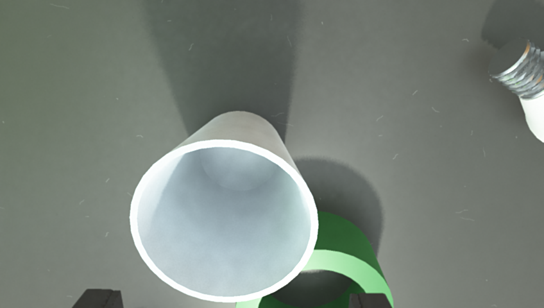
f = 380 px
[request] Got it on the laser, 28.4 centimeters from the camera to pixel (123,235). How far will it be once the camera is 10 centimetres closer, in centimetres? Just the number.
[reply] 18.4
